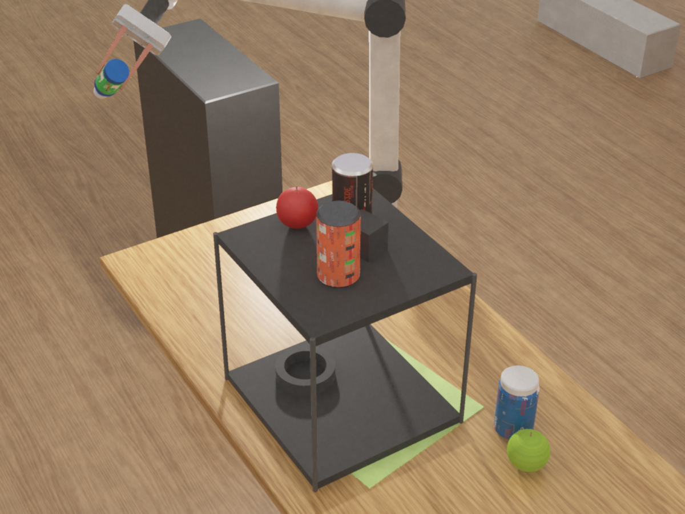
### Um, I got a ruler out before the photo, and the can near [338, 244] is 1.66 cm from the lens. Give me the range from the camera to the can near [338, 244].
About 1.66 m, going by the photo. Is 1.66 cm a typo?

